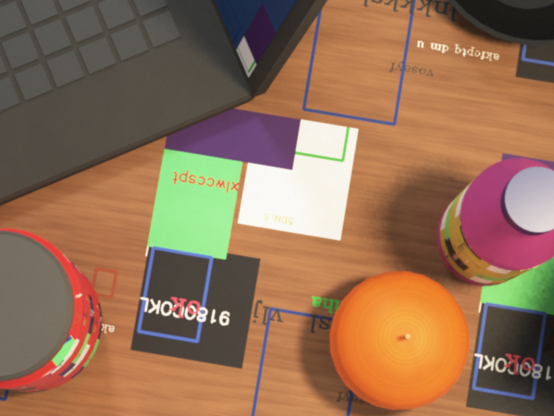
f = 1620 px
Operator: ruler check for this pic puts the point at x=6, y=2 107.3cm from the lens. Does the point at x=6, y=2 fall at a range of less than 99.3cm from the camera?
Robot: No
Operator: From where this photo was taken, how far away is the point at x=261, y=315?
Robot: The depth is 106.5cm.
